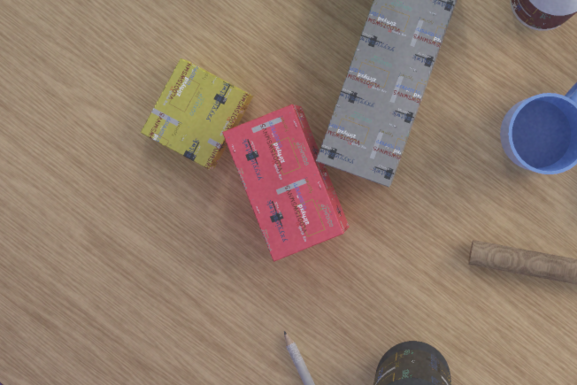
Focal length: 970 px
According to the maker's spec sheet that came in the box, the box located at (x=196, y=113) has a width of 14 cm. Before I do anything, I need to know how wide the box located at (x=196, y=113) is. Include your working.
Real size ≈ 14.0 cm, as given
No estimate is needed, so the answer is 14.0 cm.
